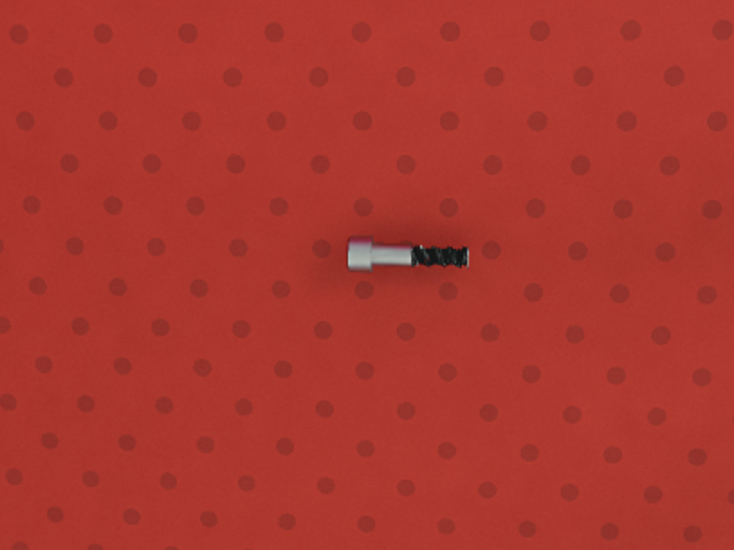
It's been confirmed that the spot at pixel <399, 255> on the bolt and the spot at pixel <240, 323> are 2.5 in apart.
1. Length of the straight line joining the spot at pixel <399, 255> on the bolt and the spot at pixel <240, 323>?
2.5 in.
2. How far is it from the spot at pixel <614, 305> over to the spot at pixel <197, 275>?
5.7 in.
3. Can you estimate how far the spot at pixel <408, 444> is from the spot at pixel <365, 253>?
2.9 in.
